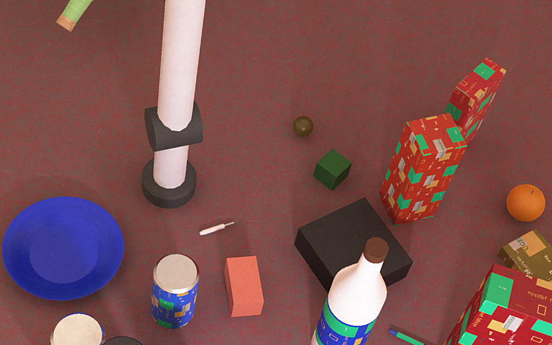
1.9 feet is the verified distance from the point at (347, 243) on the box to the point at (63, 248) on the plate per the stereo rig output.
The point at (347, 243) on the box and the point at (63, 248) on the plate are 1.9 feet apart.
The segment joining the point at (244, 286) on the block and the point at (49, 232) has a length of 1.4 feet.
